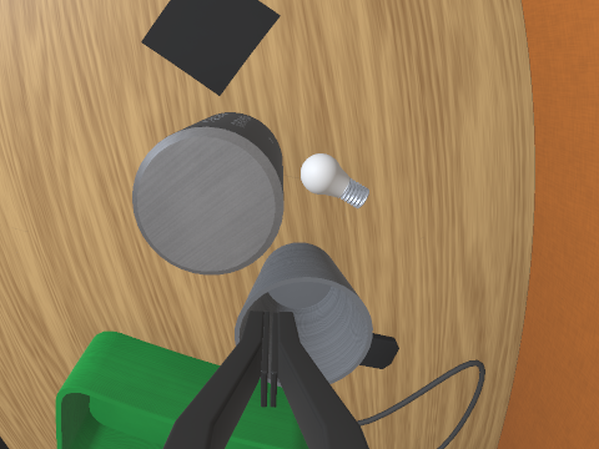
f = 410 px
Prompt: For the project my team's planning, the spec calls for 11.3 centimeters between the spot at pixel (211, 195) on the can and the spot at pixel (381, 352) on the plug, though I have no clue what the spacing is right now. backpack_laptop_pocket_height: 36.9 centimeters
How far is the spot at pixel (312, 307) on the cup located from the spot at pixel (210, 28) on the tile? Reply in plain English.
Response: 22.6 centimeters or so.

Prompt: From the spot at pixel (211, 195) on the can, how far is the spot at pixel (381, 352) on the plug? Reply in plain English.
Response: 22.8 centimeters

